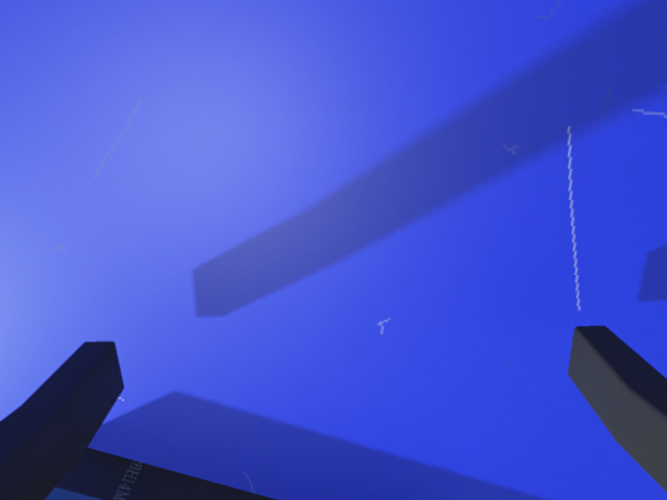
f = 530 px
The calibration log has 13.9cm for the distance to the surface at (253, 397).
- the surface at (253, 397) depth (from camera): 13.9cm
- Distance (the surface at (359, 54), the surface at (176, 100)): 4cm
